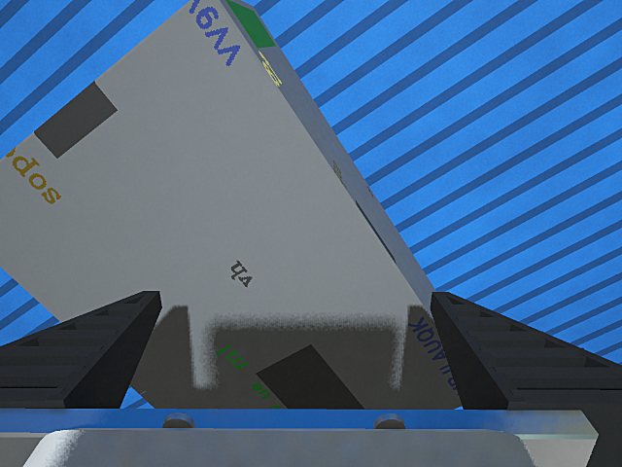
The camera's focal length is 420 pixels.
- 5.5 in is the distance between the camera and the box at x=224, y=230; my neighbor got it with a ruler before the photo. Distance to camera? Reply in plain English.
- Using the given value, 5.5 in.
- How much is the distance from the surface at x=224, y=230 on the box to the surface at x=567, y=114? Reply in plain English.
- 6.7 in
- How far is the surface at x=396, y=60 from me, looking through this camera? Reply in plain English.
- The depth is 7.6 in.
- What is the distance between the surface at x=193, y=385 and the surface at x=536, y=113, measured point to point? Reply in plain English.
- Straight line: 7.7 in.
